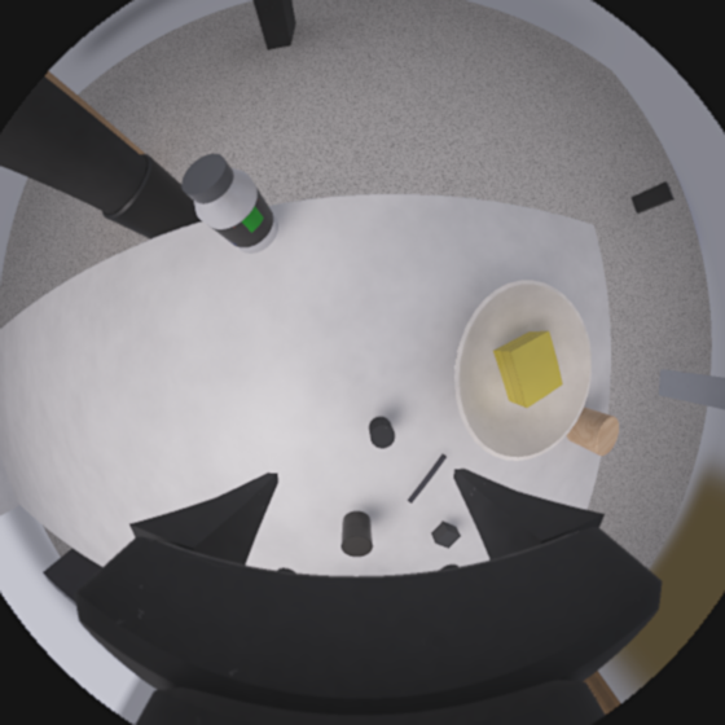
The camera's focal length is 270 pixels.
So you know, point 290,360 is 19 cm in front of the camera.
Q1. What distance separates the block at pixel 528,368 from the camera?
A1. 16.3 cm

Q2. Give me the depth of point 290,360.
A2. 19 cm

